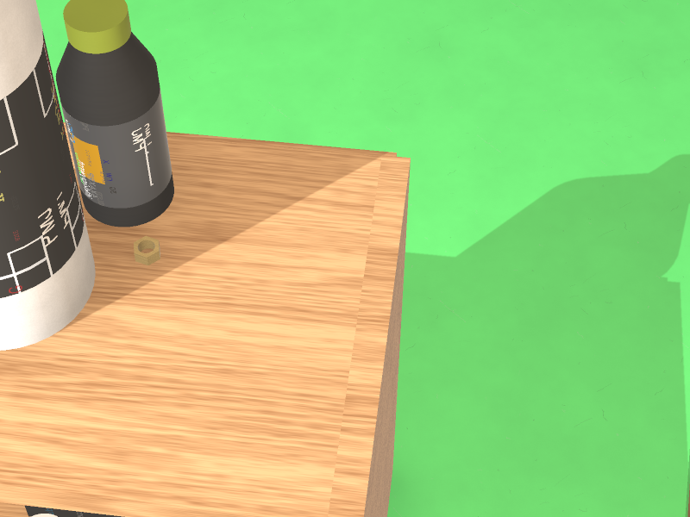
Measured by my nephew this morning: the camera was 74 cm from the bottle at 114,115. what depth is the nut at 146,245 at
~79.8 cm
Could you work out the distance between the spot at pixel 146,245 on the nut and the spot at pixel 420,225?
~55.7 cm
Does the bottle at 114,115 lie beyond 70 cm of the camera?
yes
